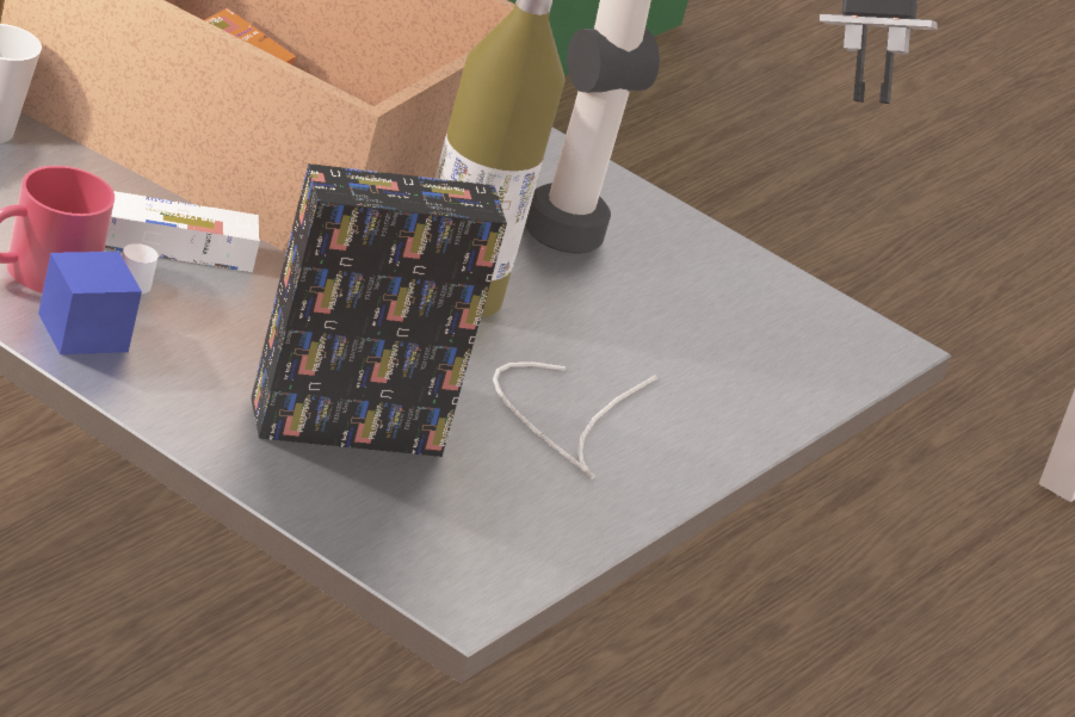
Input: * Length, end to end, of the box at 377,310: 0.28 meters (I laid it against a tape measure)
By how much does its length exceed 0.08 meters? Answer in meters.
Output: 0.2 meters
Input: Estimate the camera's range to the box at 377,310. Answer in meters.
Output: 3.43 meters
